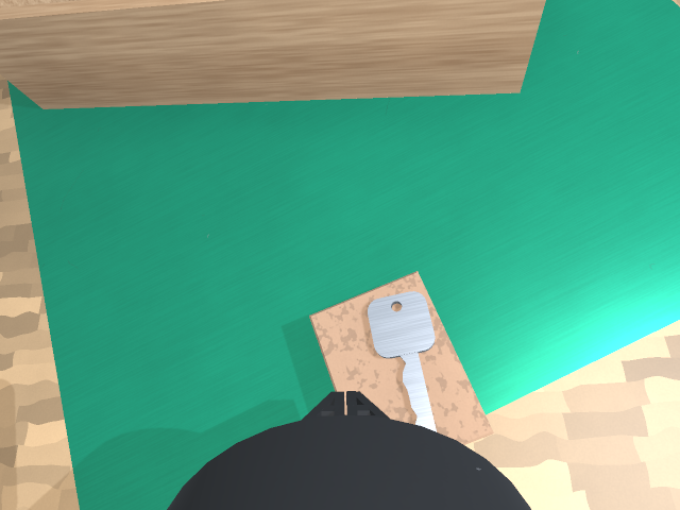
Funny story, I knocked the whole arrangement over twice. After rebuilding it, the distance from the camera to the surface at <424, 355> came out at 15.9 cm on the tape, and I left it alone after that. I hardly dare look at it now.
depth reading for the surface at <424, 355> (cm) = 15.9
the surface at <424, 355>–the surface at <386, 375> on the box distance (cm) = 1.5
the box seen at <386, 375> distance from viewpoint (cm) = 15.9
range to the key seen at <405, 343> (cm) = 15.8
